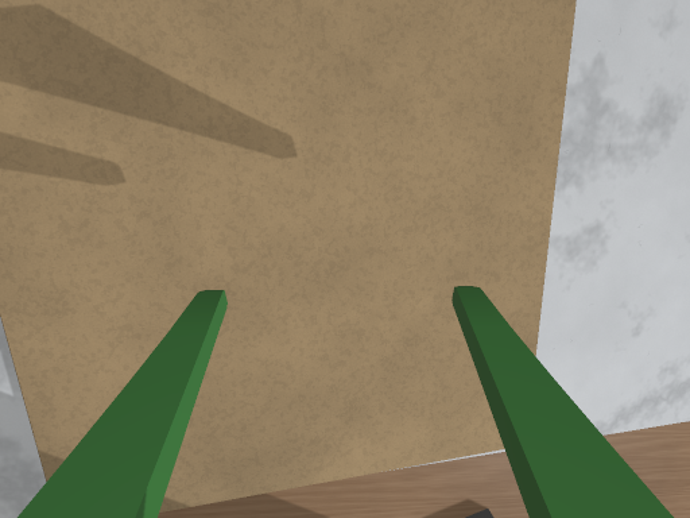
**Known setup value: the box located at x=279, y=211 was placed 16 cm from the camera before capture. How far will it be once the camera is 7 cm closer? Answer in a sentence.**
That comes to 9 cm.

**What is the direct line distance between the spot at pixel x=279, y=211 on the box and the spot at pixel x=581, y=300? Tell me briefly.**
Straight line: 19.1 cm.

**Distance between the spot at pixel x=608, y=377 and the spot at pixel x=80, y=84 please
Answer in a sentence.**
It comes to 32.4 cm.

